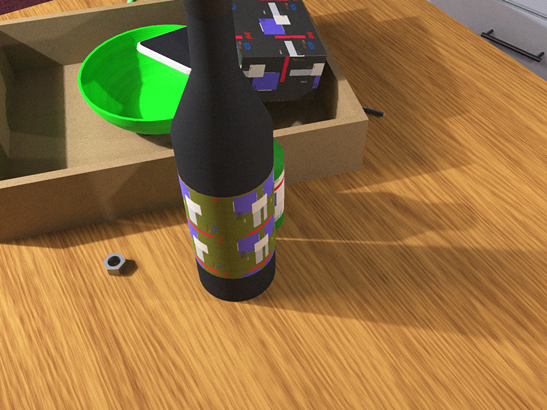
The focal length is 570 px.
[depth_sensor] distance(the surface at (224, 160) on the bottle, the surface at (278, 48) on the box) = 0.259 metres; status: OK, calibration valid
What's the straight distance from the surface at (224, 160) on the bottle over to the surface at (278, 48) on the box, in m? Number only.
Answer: 0.259
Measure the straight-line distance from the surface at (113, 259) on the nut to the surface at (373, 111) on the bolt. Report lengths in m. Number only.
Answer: 0.368
